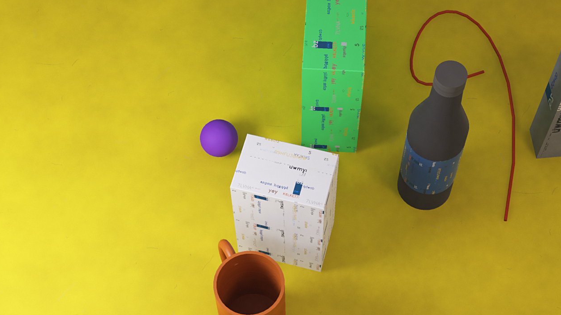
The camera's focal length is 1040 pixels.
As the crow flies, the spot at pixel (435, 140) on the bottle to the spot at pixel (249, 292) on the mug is 25.6 cm.
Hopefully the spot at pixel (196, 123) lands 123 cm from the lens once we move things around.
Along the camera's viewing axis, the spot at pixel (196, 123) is 120.6 cm out.
